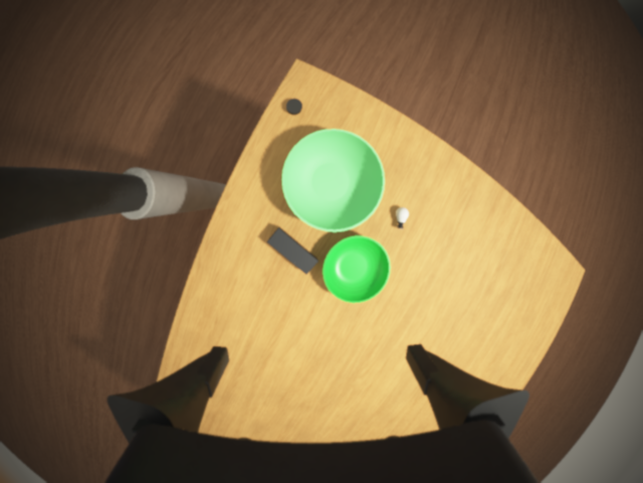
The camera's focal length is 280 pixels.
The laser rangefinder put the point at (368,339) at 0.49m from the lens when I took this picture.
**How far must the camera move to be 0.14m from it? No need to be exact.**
0.35m

